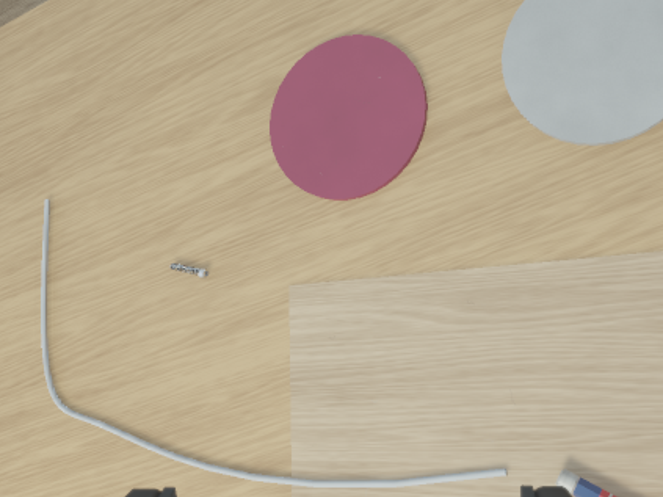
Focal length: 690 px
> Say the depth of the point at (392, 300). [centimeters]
36.7 cm
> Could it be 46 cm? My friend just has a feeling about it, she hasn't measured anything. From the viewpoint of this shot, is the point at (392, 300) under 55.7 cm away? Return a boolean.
True
